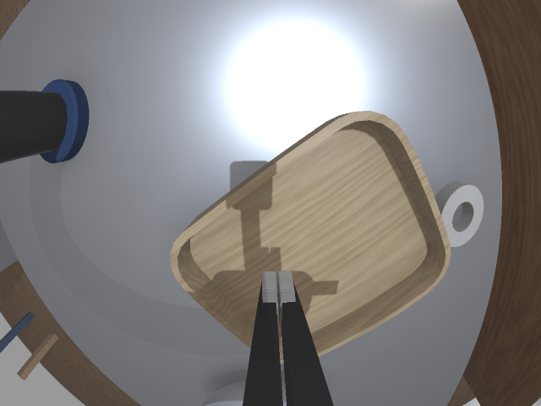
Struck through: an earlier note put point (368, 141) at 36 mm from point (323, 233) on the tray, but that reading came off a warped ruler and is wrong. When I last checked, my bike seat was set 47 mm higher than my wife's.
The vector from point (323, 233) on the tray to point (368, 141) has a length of 88 mm.
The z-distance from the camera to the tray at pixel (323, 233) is 204 mm.
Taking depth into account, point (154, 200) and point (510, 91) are 652 mm apart.
